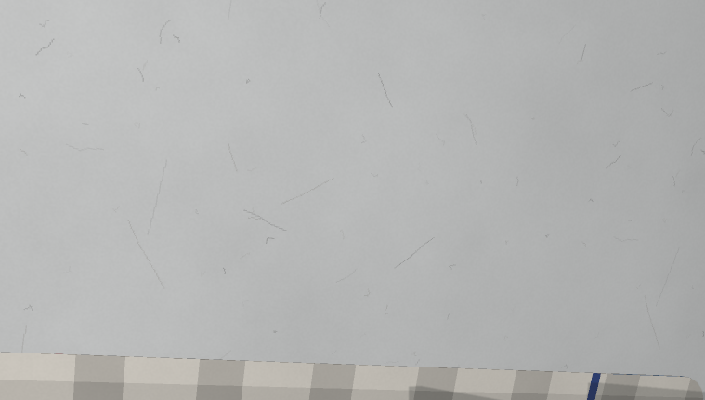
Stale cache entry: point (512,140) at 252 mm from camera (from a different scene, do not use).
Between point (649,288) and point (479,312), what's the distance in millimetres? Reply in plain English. approx 62 mm
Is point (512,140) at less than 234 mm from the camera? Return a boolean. true
